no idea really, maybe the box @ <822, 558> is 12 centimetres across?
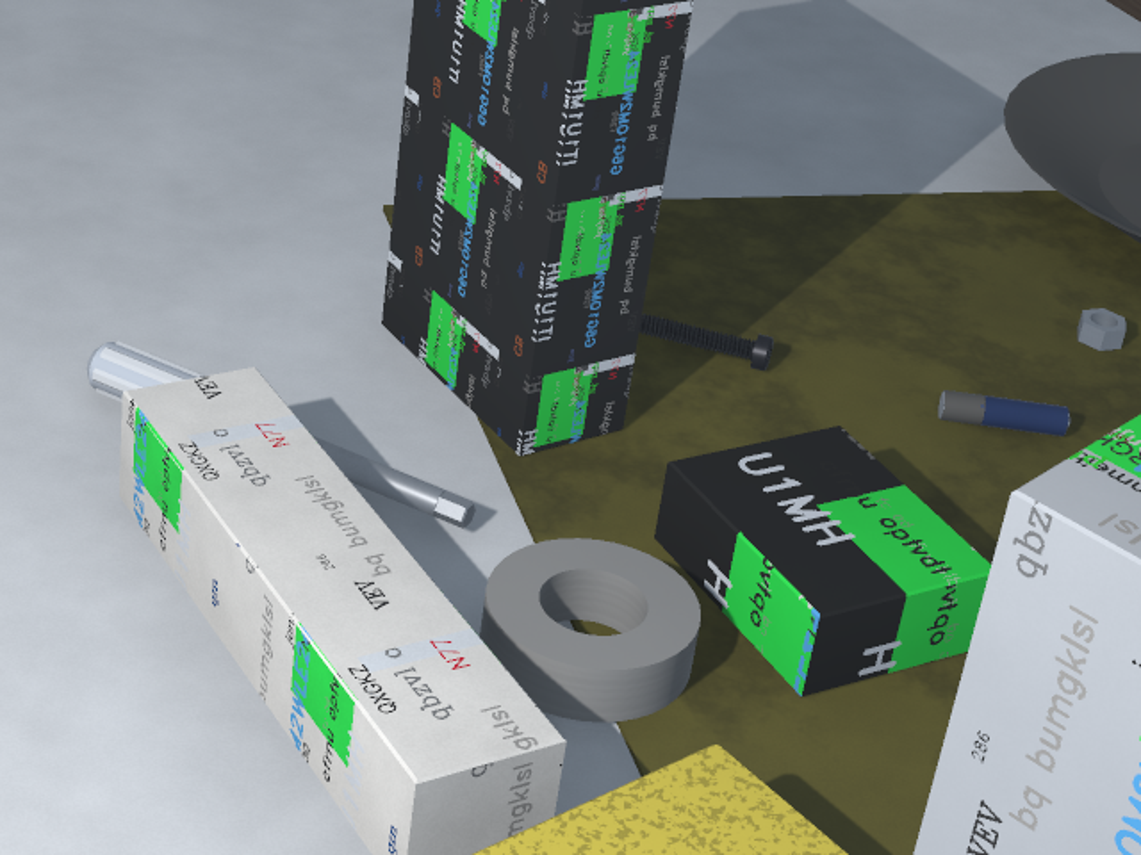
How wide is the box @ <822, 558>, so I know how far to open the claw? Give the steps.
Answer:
Depth ≈ 75.7 cm
Edge pixels: (717, 452), (927, 662)
Apparent span = sqrt((927 - 717)^2 + (662 - 452)^2) = 297 px
Focal length ≈ 2480 px
Physical span = depth * apparent span / focal length = 75.7 * 297 / 2480 = 9.1 cm
